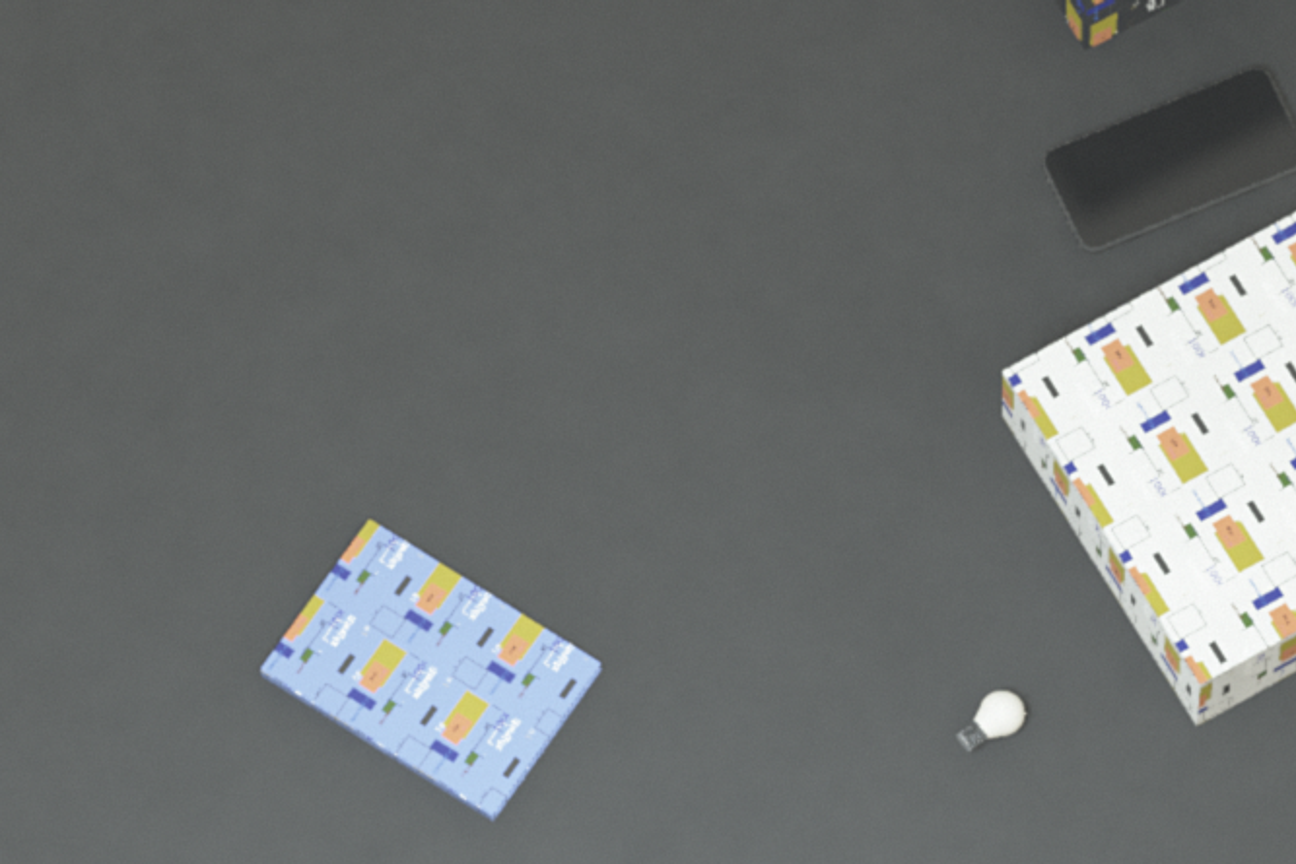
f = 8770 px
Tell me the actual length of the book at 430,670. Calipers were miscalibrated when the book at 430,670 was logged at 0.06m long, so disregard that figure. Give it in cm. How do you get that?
Depth ≈ 537.4 cm
Edges: (315, 597), (547, 742)
Size in pixels = √((547 − 315)² + (742 − 597)²) = 274 px
True size = depth × size in pixels ÷ focal length = 537.4 × 274 ÷ 8770 = 16.8 cm
